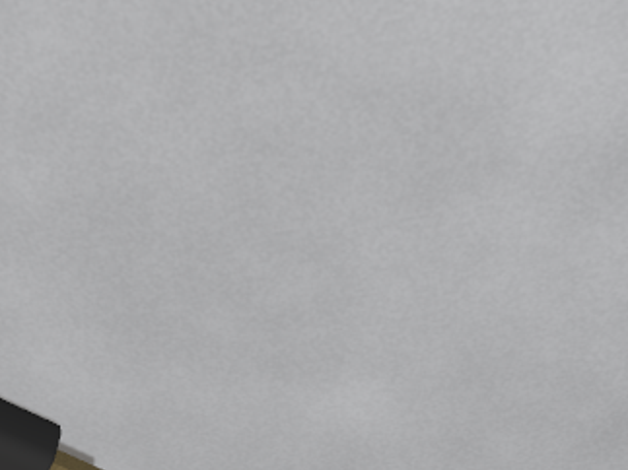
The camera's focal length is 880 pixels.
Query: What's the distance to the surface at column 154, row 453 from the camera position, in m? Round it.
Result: 0.14 m
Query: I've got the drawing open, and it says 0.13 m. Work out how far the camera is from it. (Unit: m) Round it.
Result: 0.13 m
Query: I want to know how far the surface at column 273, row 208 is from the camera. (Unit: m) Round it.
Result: 0.11 m
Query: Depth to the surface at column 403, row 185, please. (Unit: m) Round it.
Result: 0.11 m
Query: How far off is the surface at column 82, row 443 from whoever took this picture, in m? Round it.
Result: 0.13 m
